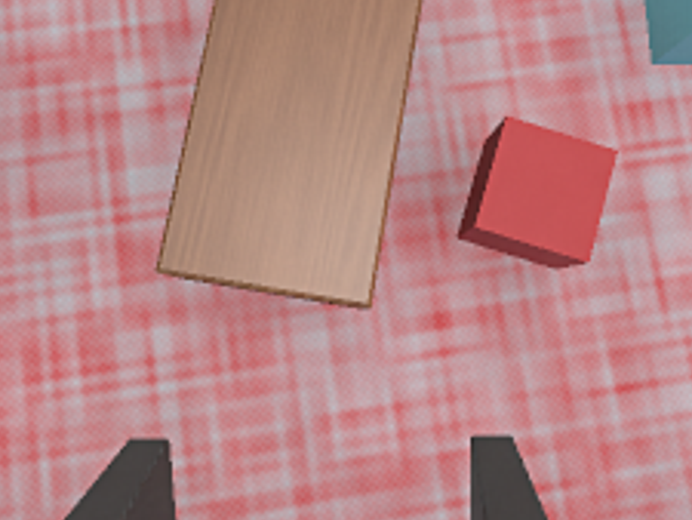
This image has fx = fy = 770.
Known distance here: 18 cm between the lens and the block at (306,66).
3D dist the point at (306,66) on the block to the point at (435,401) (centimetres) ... 10
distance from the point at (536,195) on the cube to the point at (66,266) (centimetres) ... 13
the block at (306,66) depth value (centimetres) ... 18
